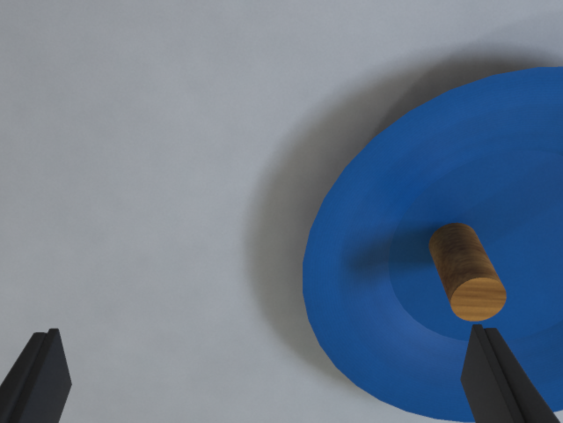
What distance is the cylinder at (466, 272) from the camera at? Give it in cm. 23
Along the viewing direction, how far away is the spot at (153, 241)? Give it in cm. 26.8
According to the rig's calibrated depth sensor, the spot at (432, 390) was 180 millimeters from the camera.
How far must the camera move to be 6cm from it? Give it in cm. 12
